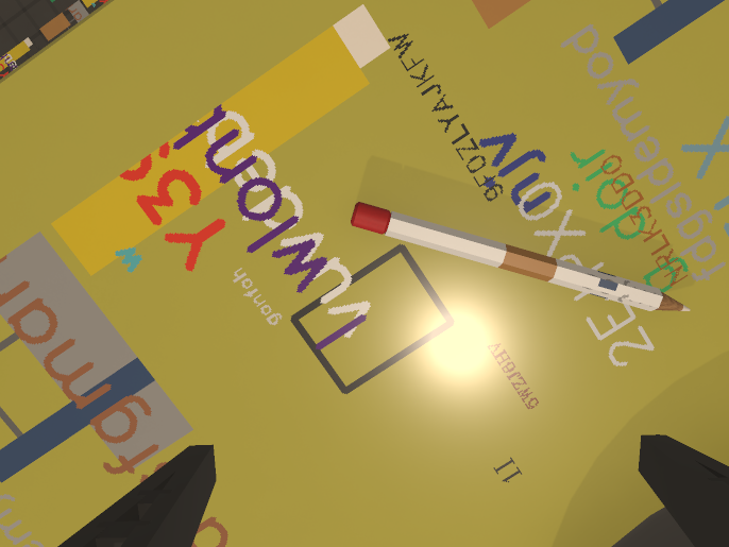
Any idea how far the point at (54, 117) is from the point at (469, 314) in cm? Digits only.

17.2

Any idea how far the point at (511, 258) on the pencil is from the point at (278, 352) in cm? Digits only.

9.7

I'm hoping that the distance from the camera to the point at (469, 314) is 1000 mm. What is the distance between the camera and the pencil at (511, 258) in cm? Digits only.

20.6

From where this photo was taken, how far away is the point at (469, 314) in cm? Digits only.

21.8

